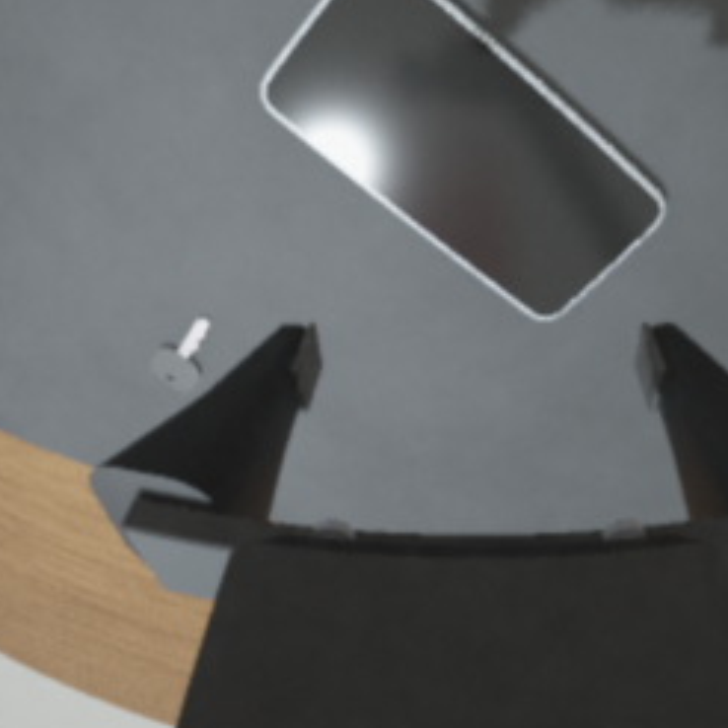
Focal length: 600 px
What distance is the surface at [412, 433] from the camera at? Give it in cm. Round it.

31

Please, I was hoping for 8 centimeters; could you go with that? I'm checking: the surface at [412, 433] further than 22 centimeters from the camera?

Yes.

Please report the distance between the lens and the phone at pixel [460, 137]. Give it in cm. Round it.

20

